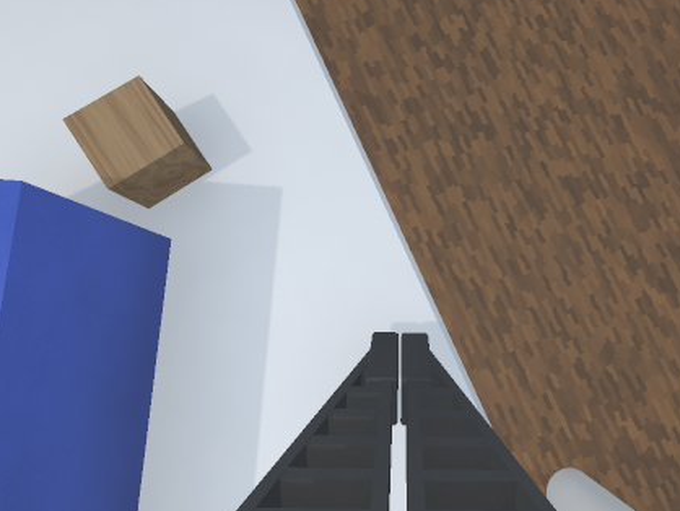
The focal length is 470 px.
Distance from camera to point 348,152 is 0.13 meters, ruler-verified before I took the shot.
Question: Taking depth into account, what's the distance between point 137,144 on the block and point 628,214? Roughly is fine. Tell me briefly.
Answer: 0.77 meters

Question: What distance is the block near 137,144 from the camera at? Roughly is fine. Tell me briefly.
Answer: That's 0.11 meters.

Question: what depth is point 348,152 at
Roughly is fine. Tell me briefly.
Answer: It's 0.13 meters.

